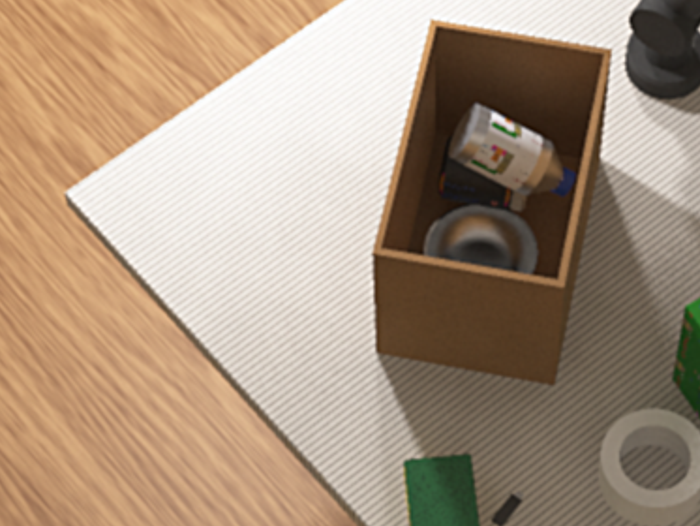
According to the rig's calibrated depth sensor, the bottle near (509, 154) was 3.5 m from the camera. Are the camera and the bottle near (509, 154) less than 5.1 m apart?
yes
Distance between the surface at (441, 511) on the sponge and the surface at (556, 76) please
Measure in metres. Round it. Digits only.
0.6
